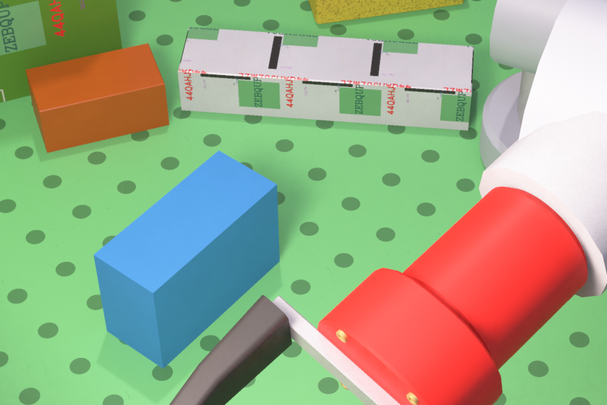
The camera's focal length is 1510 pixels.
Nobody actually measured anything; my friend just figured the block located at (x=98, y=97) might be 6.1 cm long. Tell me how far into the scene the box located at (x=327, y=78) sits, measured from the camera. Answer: 101.6 cm
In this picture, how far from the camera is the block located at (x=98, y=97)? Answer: 99.7 cm
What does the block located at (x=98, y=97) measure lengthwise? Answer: 8.7 cm
